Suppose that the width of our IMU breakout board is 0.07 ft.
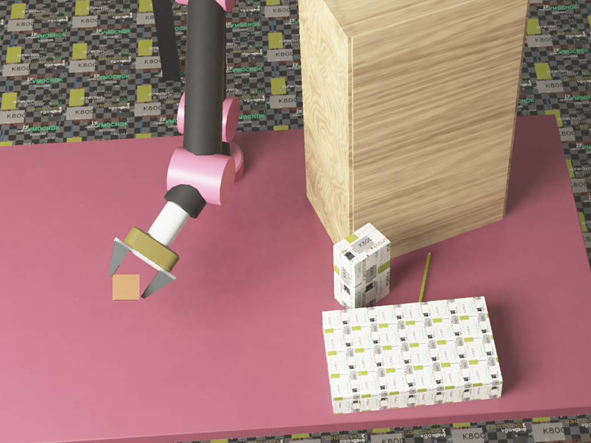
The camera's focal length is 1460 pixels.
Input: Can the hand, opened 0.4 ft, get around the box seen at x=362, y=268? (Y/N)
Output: Y.
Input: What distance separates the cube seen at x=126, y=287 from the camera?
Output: 8.5 ft.
